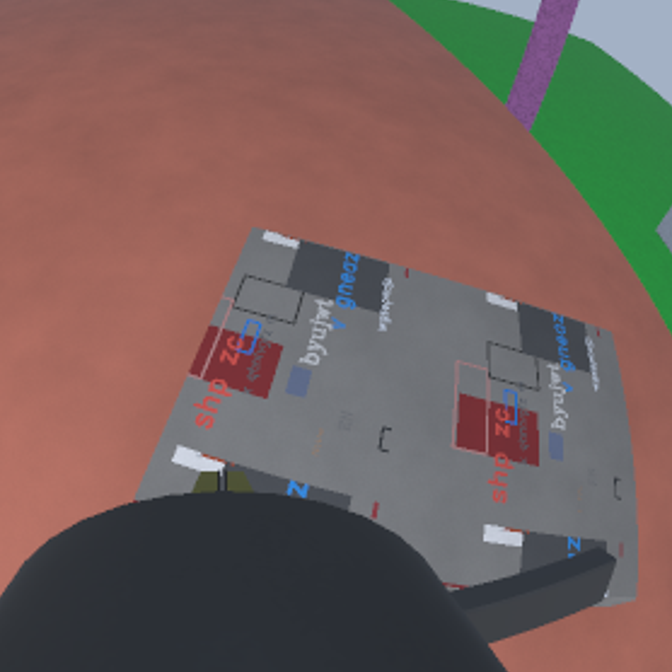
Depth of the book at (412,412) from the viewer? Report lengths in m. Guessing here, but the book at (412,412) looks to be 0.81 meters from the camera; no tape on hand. 0.188 meters
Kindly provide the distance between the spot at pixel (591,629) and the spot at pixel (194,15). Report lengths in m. 0.679 meters
